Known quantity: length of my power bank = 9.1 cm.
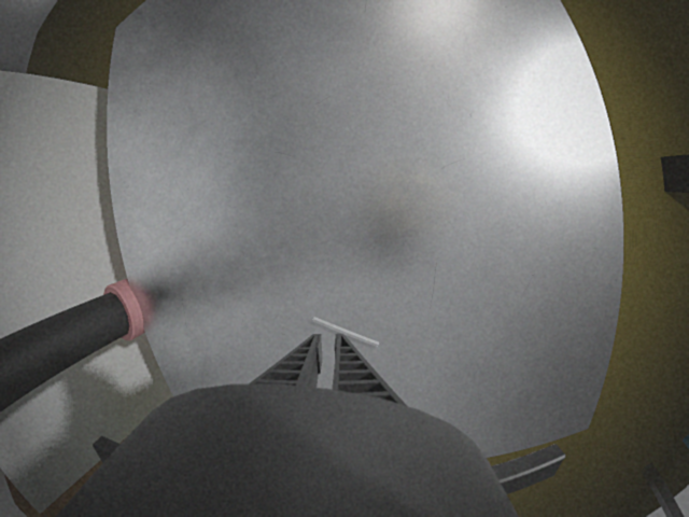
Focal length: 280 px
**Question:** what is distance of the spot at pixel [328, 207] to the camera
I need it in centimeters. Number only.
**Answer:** 23

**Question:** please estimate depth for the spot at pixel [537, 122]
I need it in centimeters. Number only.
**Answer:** 17.6

